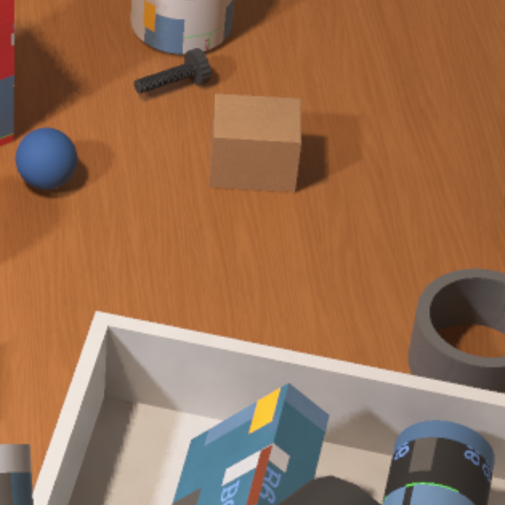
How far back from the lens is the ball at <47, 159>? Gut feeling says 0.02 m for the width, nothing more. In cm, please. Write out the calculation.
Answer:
True size ~ 4.4 cm
Edge pixels: (16, 159), (76, 159)
Size in pixels = 76 - 16 = 60 px
Focal length ~ 2330 px
Depth = focal length * true size / size in pixels = 2330 * 4.4 / 60 = 170.9 cm
